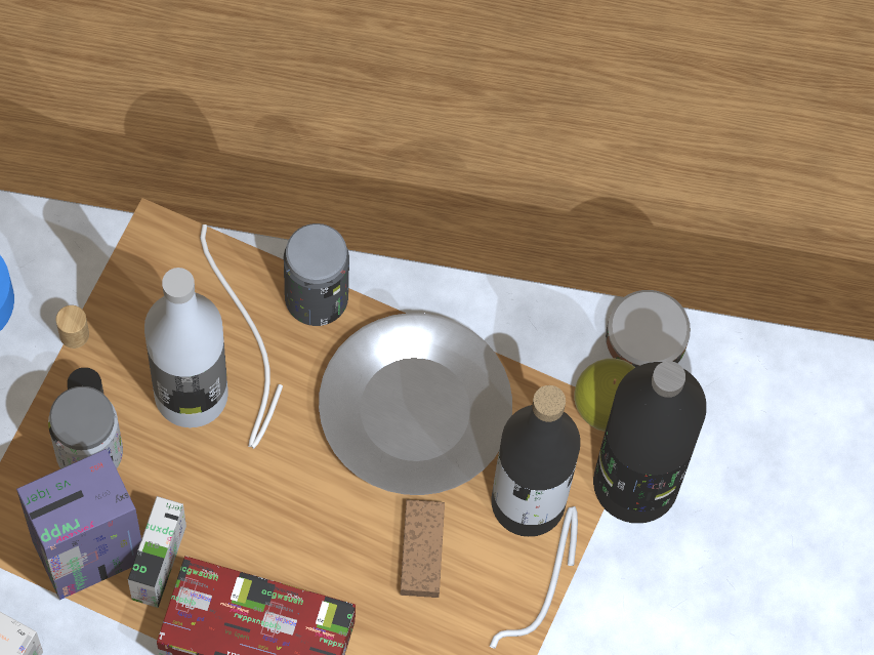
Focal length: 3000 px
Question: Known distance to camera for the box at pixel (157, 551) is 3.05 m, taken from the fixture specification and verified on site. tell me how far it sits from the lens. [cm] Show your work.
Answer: Distance from the camera: about 305.0 cm (from the question)
There's nothing to calculate: the depth is 305.0 cm.
